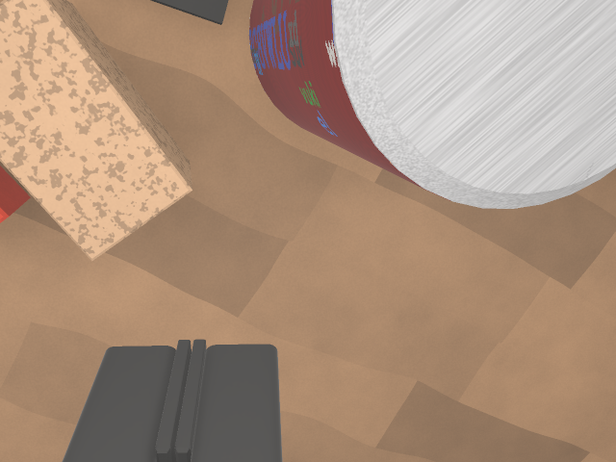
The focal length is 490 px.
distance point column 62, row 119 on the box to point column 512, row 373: 23.5 centimetres
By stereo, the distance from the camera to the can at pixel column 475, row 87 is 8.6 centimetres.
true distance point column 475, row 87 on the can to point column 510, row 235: 16.3 centimetres
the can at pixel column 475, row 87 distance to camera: 8.6 centimetres
